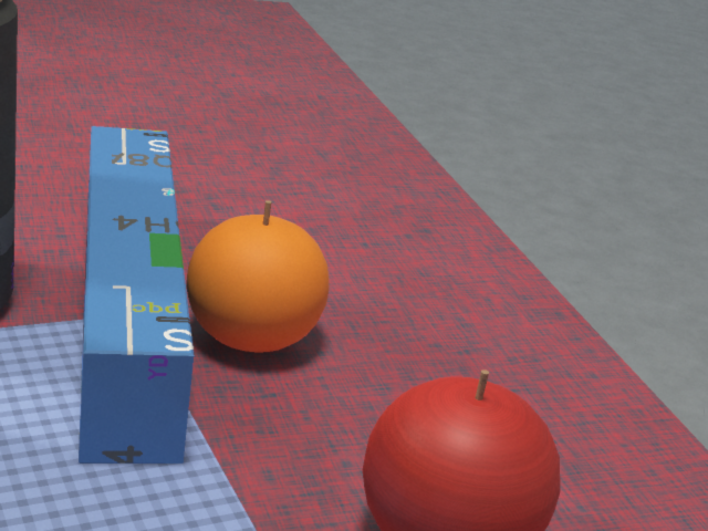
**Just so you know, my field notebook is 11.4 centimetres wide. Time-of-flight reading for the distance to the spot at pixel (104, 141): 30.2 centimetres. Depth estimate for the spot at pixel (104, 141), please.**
30.2 centimetres

